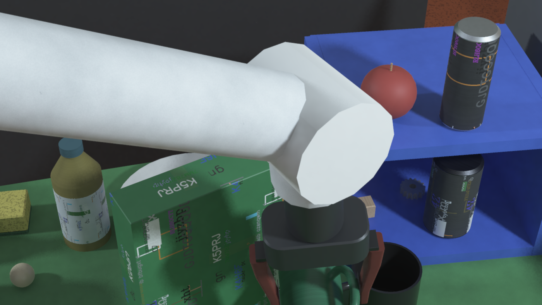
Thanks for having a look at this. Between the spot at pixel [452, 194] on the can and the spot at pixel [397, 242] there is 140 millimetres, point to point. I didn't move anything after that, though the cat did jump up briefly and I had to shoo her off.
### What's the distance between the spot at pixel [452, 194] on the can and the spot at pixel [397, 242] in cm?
14

